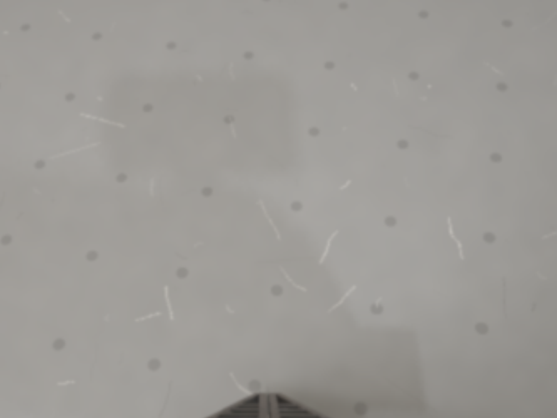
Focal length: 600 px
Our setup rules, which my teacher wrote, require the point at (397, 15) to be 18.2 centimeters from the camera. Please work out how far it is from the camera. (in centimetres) Maybe 23 centimeters.
